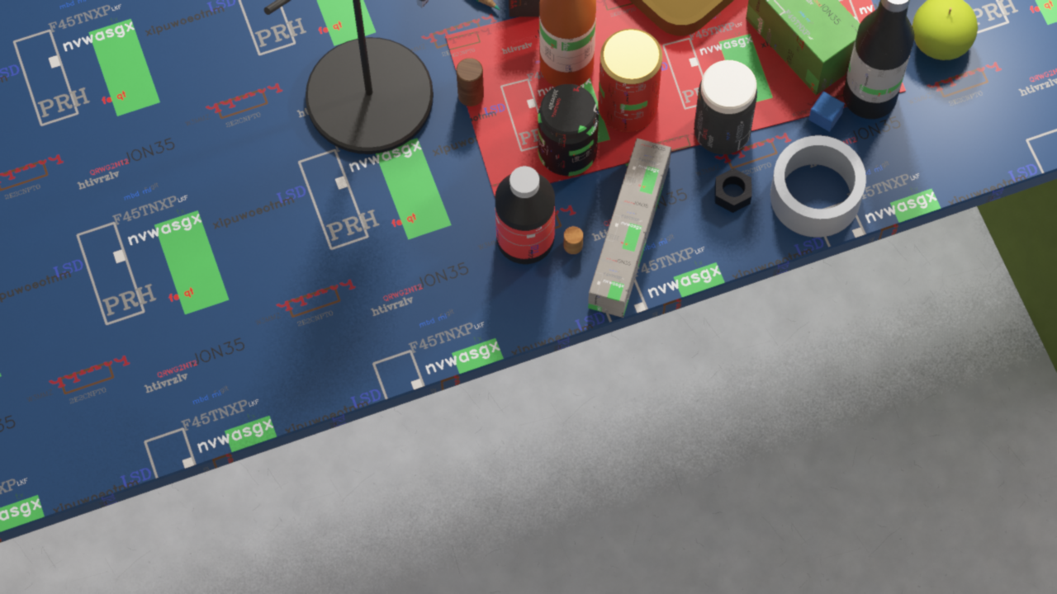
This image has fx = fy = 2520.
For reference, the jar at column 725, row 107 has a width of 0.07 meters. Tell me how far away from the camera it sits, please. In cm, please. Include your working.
True size ≈ 7.0 cm, as given
Endpoints: (697, 102), (754, 112)
Size in pixels = √((754 - 697)² + (112 - 102)²) = 58 px
Distance = focal length · true size / size in pixels = 2520 · 7.0 / 58 = 304.1 cm
